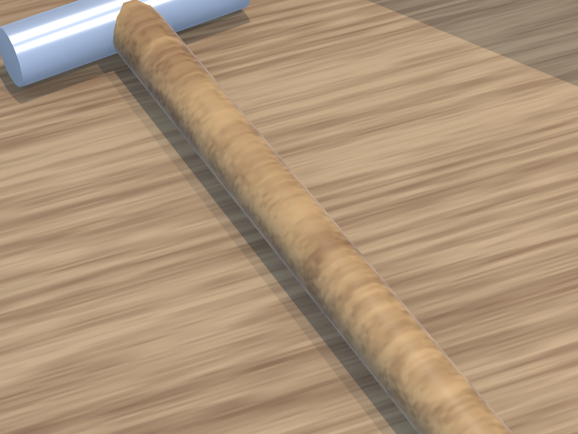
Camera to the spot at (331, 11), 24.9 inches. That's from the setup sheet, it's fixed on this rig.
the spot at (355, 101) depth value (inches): 23.5
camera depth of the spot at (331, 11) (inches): 24.9
